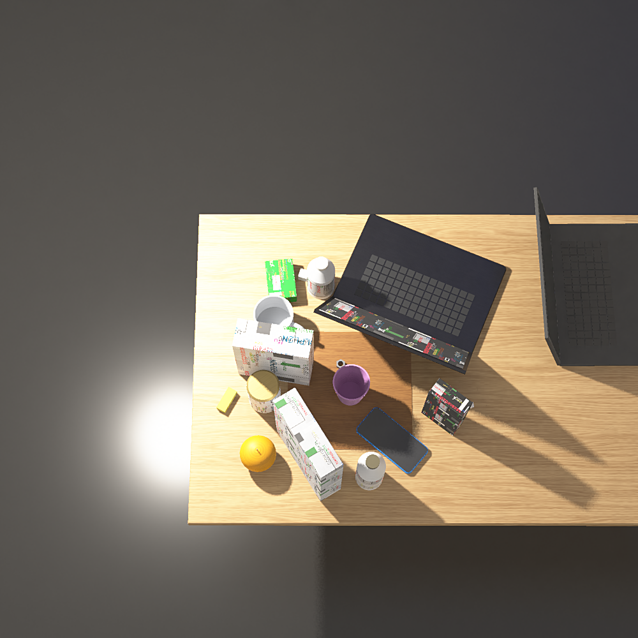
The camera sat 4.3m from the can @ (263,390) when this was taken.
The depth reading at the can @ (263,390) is 4.3m.
